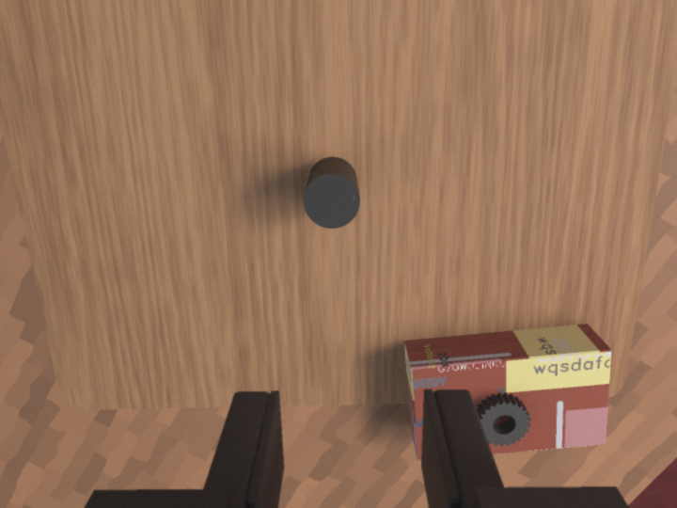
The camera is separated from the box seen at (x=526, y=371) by 31 cm.
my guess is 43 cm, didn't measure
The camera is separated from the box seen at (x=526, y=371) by 31 cm.
